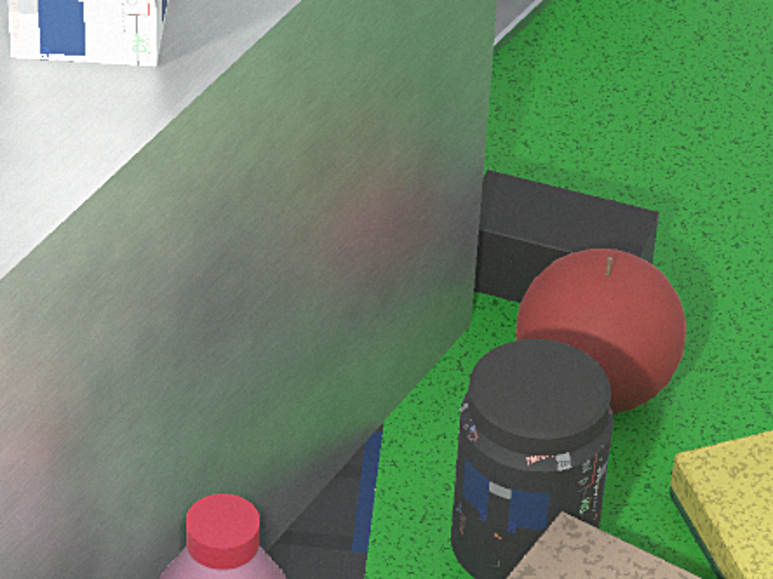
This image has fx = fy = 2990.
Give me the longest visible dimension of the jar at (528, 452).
0.1 meters

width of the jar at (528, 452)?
0.07 meters

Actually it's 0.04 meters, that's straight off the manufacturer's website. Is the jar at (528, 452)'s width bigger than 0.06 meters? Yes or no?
no

